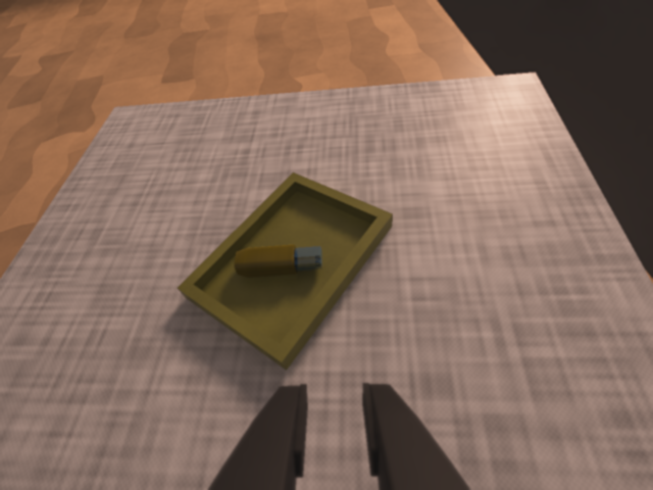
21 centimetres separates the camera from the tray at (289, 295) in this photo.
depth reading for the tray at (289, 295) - 21 centimetres
